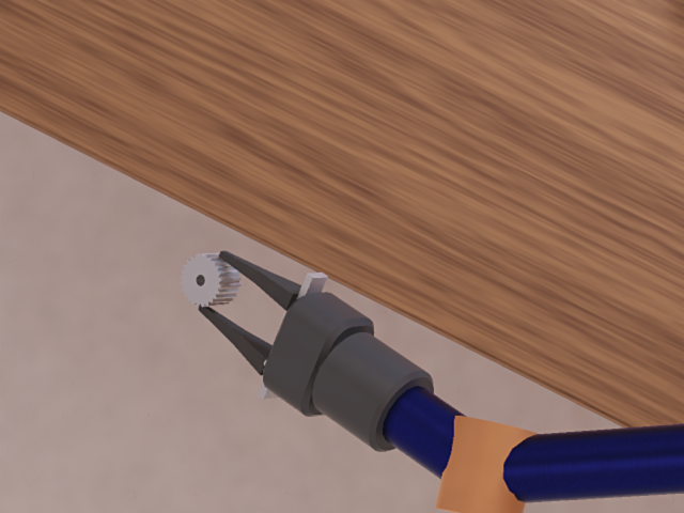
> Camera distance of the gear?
173cm
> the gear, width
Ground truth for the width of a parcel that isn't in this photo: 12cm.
4cm
